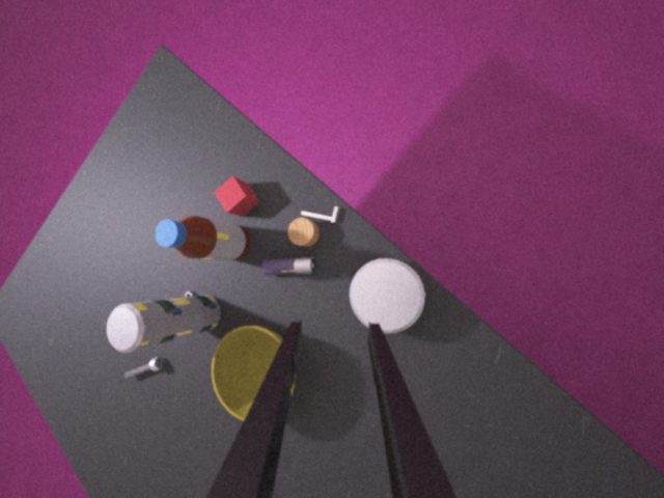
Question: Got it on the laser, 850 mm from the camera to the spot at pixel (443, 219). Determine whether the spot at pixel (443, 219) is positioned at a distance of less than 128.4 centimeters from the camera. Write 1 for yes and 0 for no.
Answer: 1

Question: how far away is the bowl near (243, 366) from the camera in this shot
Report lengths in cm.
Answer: 34.6 centimeters

